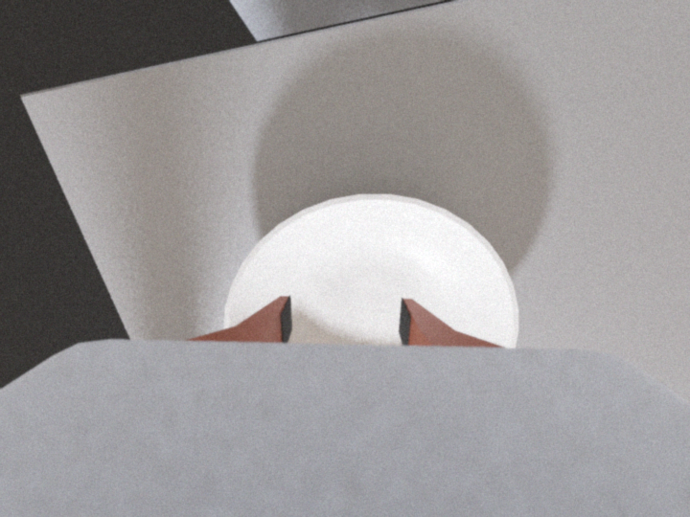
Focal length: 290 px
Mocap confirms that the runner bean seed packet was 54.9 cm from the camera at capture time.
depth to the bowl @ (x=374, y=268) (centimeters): 19.6
